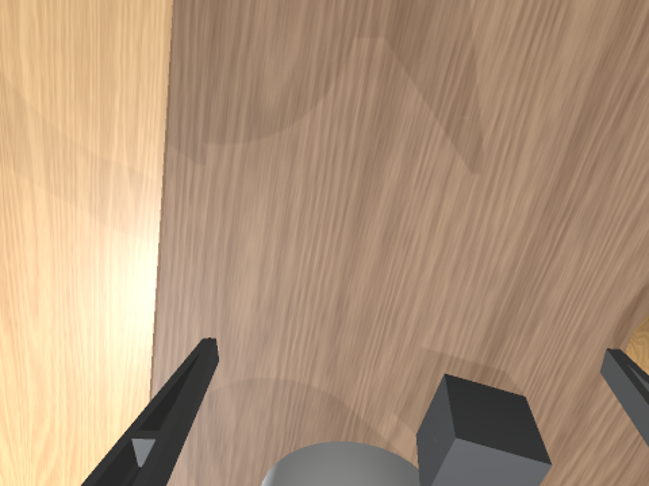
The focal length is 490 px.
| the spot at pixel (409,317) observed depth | 186 millimetres |
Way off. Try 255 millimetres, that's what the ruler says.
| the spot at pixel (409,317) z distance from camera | 255 millimetres |
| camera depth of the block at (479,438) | 226 millimetres |
